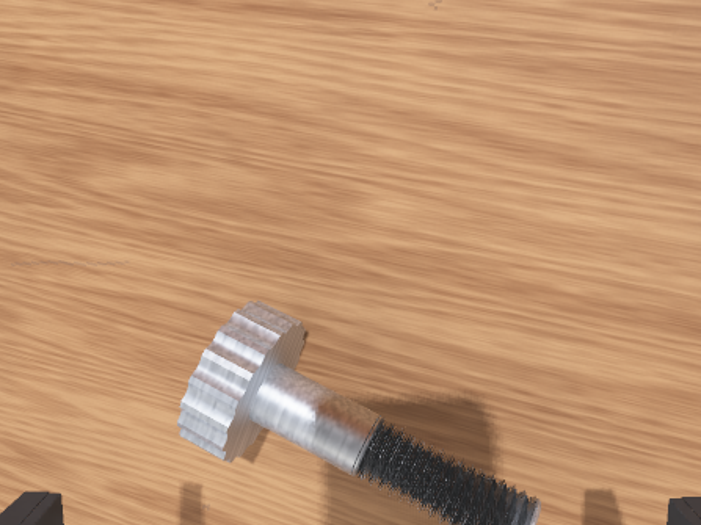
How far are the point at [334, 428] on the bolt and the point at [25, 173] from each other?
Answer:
0.122 m
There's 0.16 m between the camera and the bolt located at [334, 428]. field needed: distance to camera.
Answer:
0.16 m
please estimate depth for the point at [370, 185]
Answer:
0.175 m
